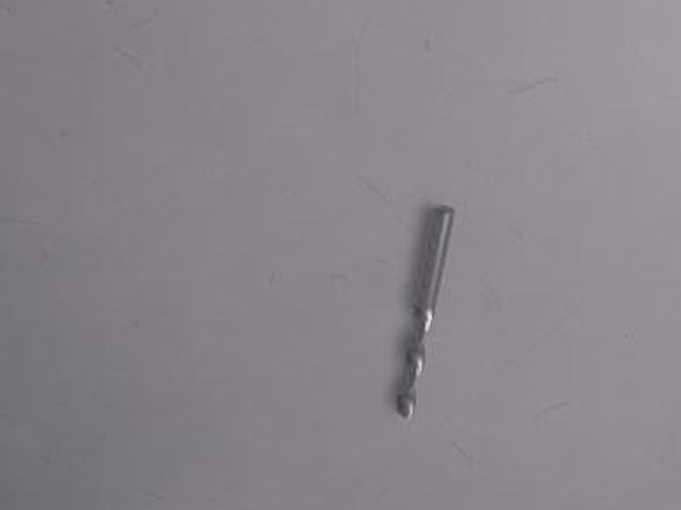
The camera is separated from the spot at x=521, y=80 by 19 cm.
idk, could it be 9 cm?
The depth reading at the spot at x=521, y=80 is 19 cm.
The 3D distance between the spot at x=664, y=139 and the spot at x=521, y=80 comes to 4 cm.
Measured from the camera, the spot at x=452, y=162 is 19 cm away.
